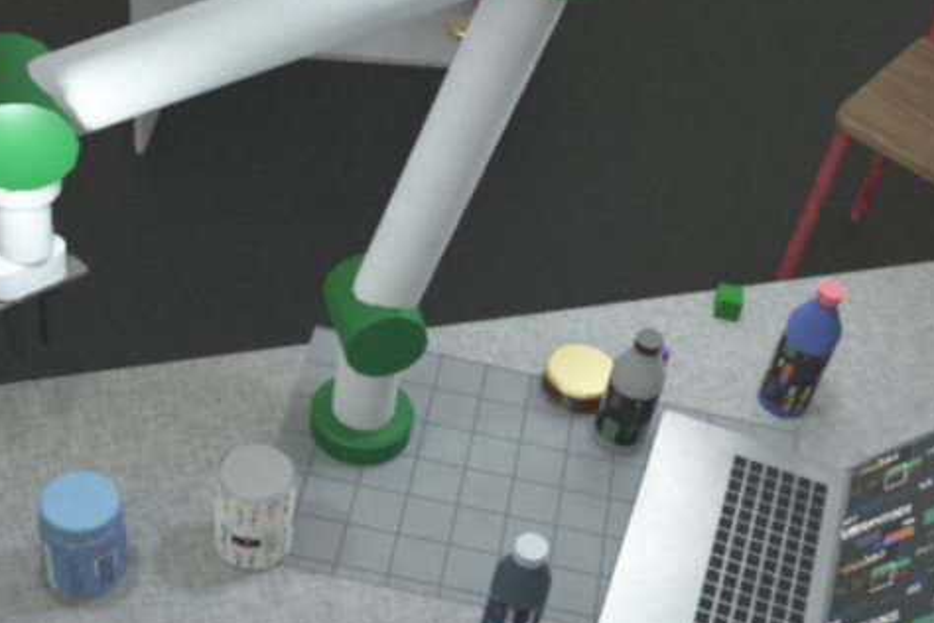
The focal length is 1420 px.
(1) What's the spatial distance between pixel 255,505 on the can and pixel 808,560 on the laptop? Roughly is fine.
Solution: Approximately 2 feet.
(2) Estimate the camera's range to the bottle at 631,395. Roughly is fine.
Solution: 5 feet or so.
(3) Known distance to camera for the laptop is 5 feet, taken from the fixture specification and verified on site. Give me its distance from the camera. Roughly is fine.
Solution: The depth is 5 feet.
